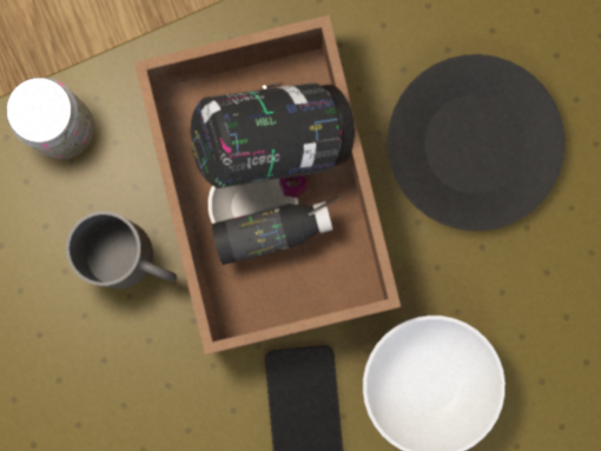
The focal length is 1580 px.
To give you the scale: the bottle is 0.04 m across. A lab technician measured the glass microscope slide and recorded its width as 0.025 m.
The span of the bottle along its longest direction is 0.11 m.
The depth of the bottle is 1.53 m.
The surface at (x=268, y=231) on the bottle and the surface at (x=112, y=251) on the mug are 0.18 m apart.
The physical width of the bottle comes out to 0.04 m.
